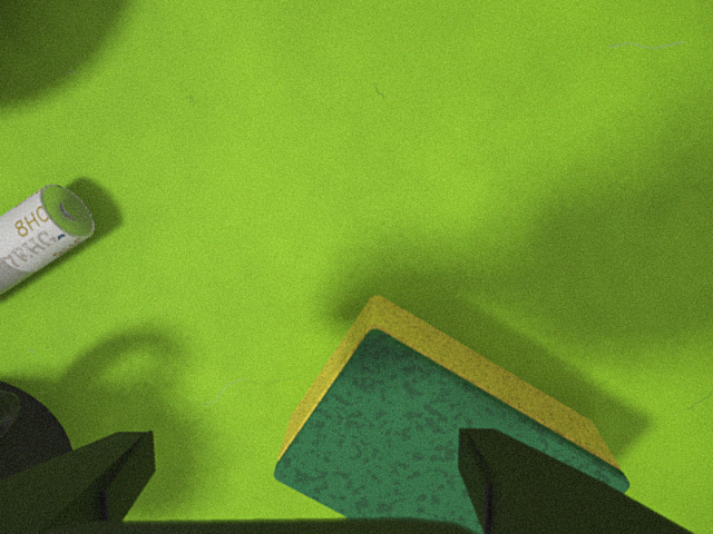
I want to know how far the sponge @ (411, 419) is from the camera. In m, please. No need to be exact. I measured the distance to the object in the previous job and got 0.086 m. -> 0.17 m
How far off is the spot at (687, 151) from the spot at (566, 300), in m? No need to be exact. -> 0.06 m
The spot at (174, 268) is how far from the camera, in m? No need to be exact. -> 0.19 m
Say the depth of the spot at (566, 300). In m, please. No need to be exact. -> 0.19 m
